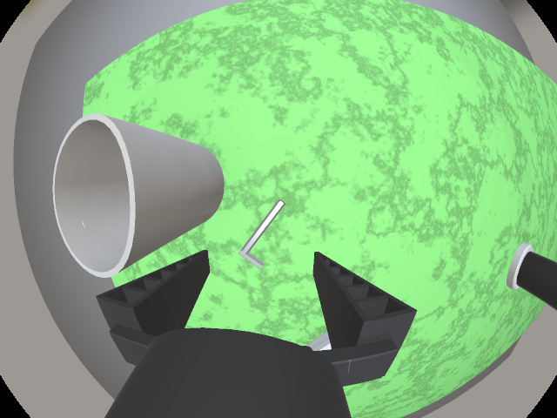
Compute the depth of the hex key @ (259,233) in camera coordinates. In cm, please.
17.3
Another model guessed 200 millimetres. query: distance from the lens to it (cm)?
17.3
